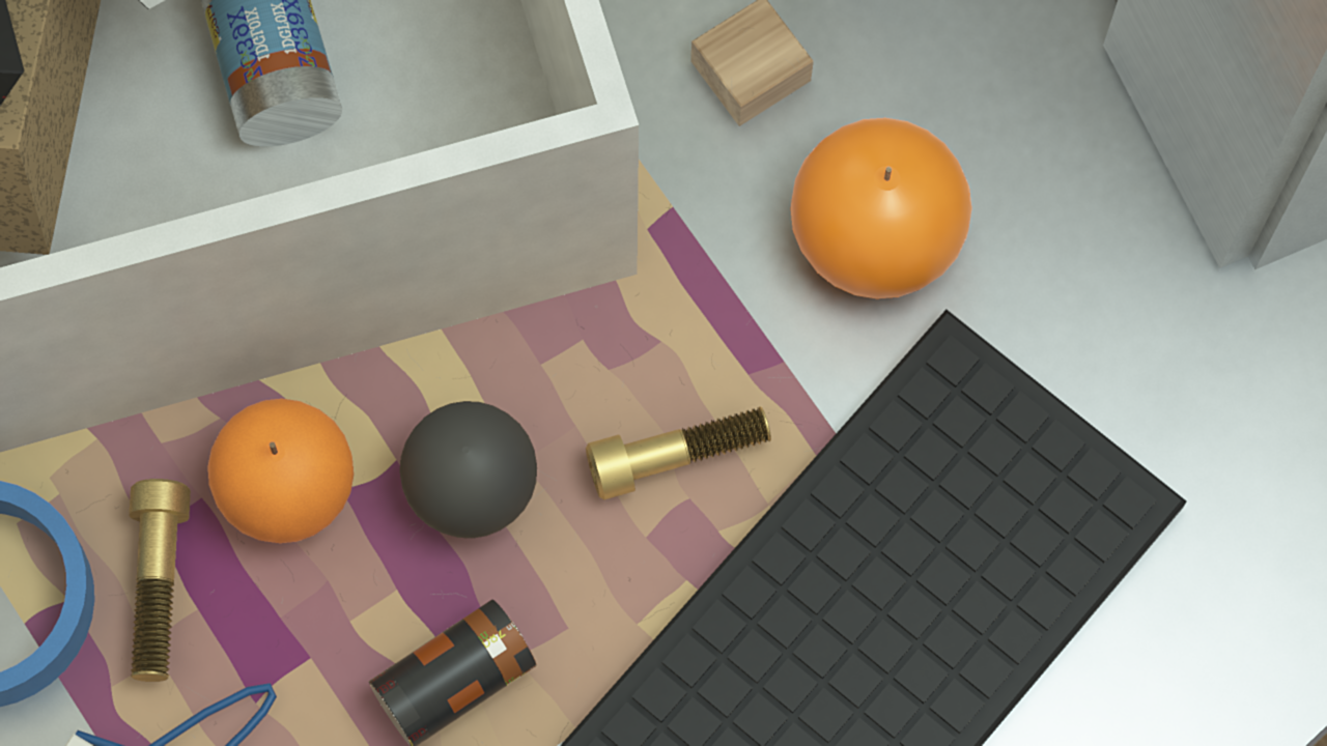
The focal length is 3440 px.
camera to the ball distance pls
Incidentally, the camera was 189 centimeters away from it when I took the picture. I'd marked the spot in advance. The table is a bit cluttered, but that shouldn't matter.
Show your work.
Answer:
Distance from the camera = 189.0 cm (your figure)
No estimate is needed, so the answer is 189.0 cm.
